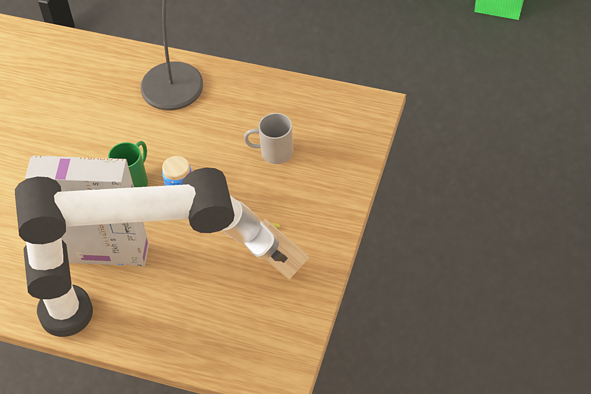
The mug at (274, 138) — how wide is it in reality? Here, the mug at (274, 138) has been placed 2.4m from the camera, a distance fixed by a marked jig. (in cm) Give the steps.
Depth ≈ 240.0 cm (your figure)
Edges: (259, 122), (292, 155)
Span in the image = √((292 - 259)² + (155 - 122)²) = 47 px
Focal length ≈ 1100 px
Real span = depth · span in the image / focal length = 240.0 · 47 / 1100 = 10.3 cm
